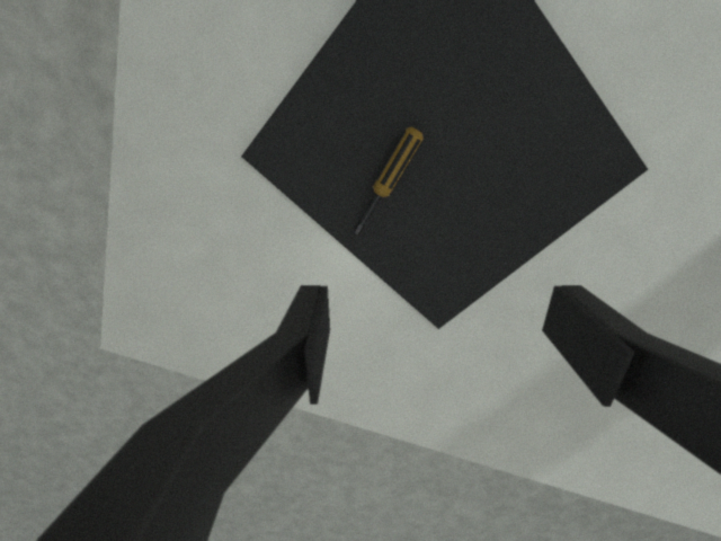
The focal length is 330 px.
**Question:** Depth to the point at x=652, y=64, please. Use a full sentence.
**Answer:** The camera sees the point at x=652, y=64 at a depth of 0.253 metres.

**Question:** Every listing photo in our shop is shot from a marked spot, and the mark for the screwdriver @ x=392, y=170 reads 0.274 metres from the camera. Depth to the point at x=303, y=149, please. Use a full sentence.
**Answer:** The distance between the lens and the point at x=303, y=149 is 0.285 metres.

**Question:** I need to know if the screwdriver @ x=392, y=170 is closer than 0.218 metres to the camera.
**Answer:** no

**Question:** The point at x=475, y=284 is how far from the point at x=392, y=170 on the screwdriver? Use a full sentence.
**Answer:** From the point at x=392, y=170 on the screwdriver to the point at x=475, y=284 it is 0.148 metres.

